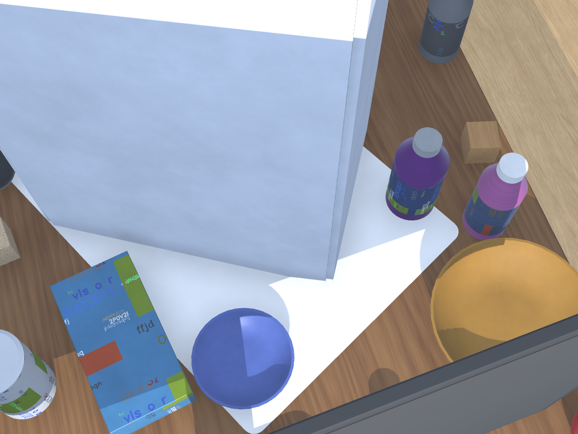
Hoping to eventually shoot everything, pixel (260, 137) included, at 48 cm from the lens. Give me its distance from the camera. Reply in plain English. I'd estimate 63.6 cm.
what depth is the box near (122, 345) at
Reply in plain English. Looks like 83.6 cm.
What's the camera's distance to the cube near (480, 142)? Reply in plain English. About 94.6 cm from the camera.
